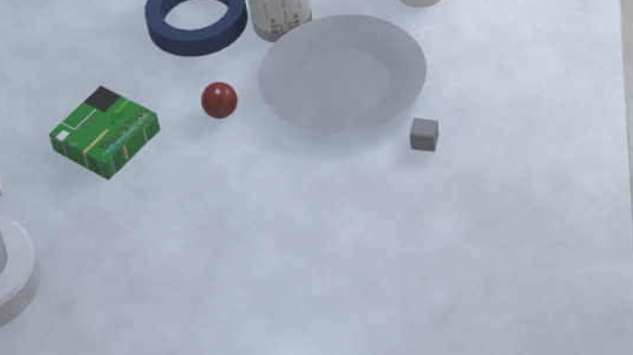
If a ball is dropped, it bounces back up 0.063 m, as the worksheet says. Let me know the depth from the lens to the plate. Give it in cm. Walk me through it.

Physical size ≈ 17.0 cm
Edge pixels: (259, 73), (426, 73)
Apparent size = 426 - 259 = 167 px
Focal length ≈ 1700 px
Distance from the camera = focal length * physical size / apparent size = 1700 * 17.0 / 167 = 173.1 cm
